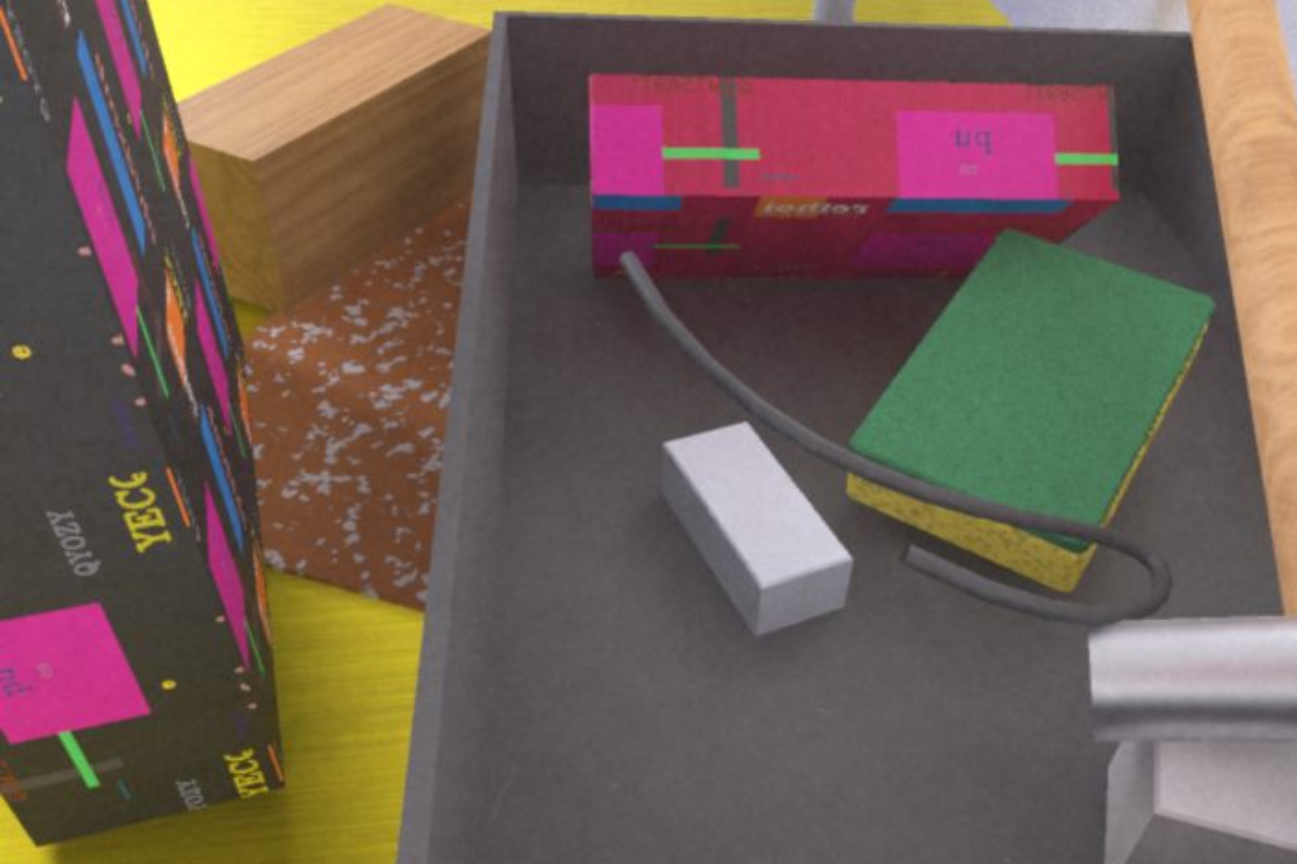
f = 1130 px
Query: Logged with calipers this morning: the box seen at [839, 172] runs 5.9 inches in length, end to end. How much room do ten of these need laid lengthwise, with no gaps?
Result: 59 inches
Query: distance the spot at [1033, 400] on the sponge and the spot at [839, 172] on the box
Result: ~3.3 inches
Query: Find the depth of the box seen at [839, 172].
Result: ~12.4 inches
